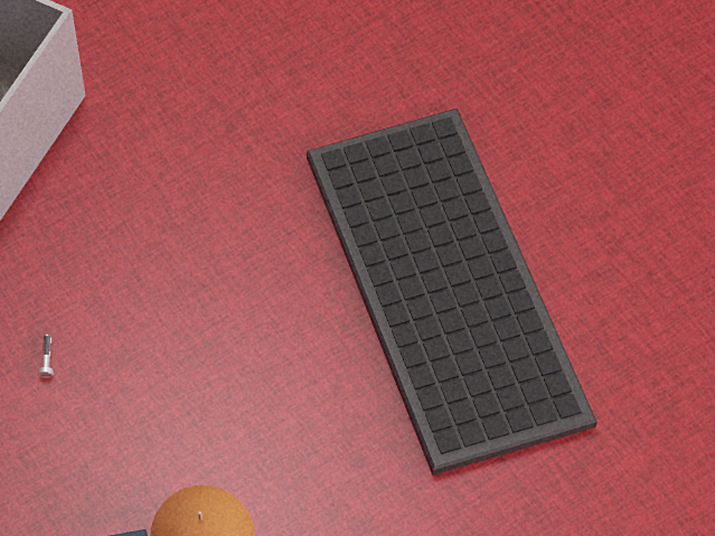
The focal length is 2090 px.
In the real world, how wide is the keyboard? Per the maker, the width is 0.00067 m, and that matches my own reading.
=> About 0.13 m, going by the photo. Is 0.00067 m a typo?
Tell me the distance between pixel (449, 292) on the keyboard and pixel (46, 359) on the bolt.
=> 0.32 m
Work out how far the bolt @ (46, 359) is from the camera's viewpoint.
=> 1.65 m
